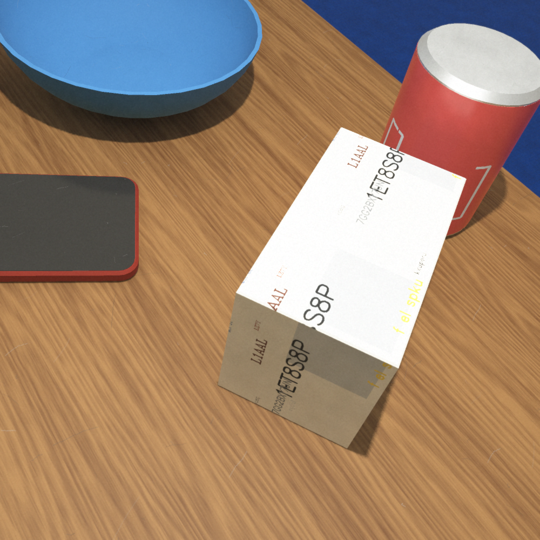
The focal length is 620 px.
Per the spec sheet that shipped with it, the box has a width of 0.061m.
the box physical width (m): 0.061
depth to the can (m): 0.279
